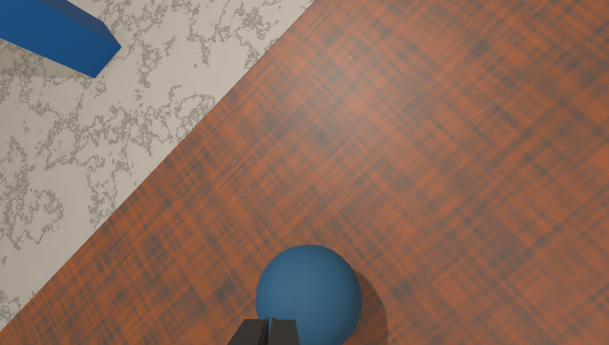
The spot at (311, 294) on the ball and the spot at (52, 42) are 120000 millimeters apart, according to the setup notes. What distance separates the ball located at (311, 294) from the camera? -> about 186 millimeters
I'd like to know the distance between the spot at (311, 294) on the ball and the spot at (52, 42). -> Roughly 1480 millimeters. The 120000 millimeters figure must have the wrong number or unit.
